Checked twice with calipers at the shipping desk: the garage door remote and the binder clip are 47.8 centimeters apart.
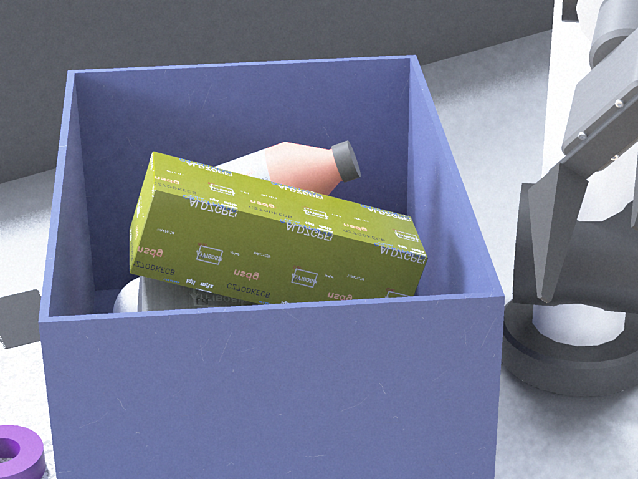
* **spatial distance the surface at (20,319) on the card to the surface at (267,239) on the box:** 38.9 centimeters
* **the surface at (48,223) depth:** 156.6 centimeters
